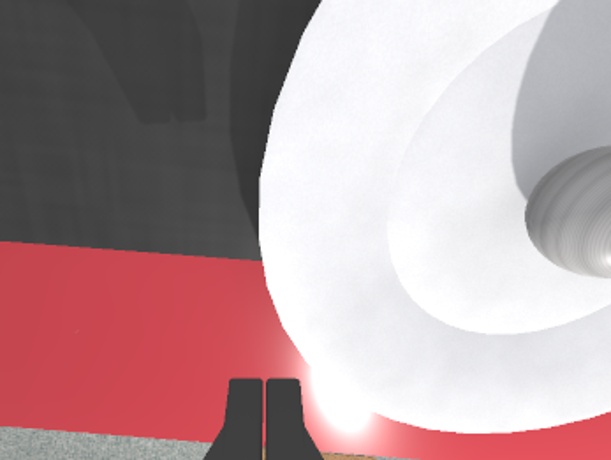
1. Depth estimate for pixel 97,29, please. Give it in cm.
10 cm
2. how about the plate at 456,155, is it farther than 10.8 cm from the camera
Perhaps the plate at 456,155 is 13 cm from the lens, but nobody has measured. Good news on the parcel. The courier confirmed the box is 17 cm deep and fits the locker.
yep
